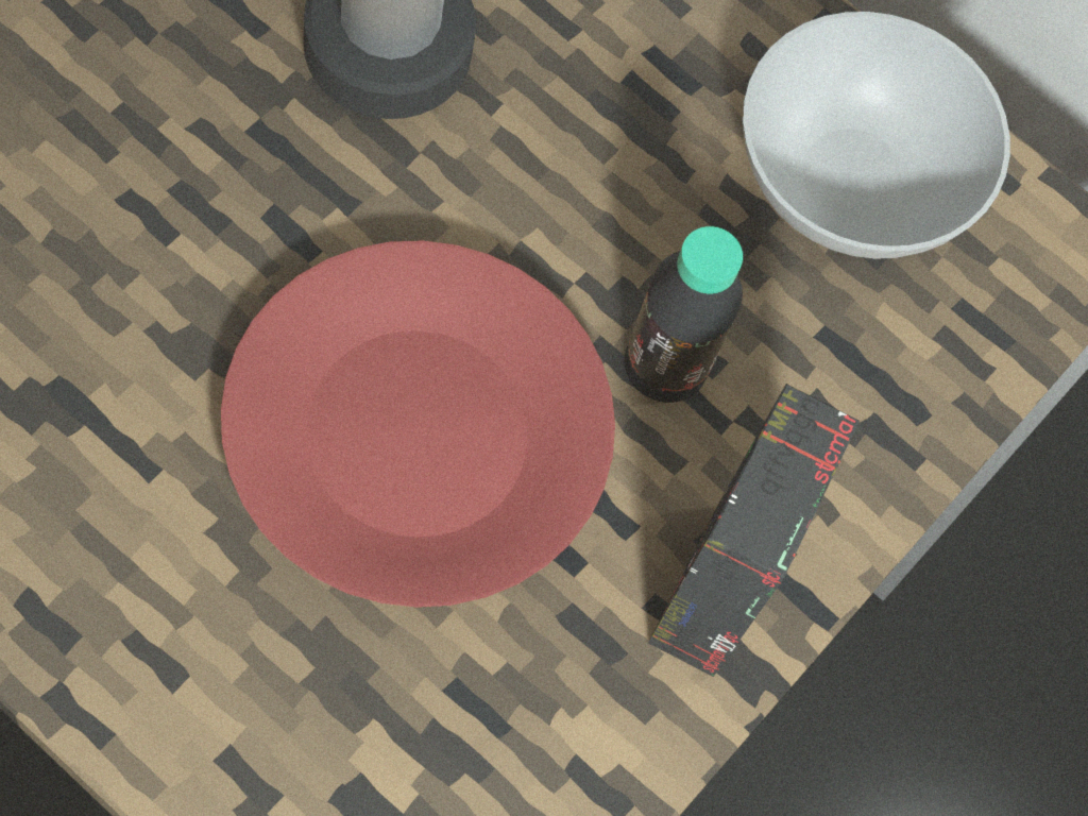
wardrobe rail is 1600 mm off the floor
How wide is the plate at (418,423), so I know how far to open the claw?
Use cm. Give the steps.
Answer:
Depth ≈ 111.8 cm
Edges: (221, 423), (614, 423)
Apparent size = 614 − 221 = 393 px
Focal length ≈ 2160 px
True size = depth × apparent size / focal length = 111.8 × 393 / 2160 = 20.3 cm
